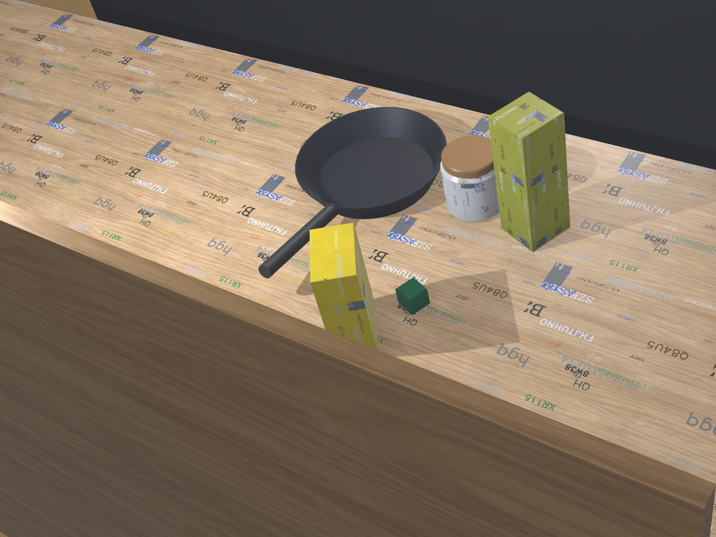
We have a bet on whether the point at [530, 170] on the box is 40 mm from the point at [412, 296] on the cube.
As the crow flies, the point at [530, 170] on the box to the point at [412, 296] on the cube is 230 mm.
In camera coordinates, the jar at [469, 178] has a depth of 1447 mm.
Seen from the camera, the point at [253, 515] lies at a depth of 1166 mm.
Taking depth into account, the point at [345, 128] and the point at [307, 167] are 103 mm apart.
